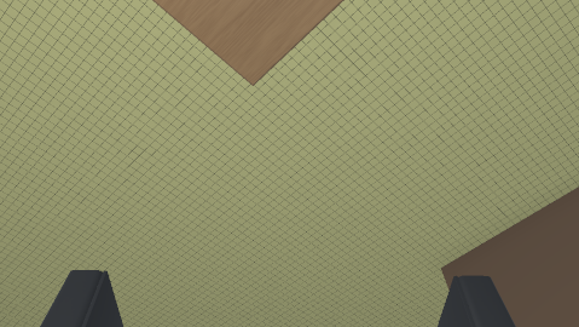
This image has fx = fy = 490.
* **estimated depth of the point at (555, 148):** 4.4 ft
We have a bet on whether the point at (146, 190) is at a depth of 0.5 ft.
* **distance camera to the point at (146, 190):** 4.6 ft
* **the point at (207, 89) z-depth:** 4 ft
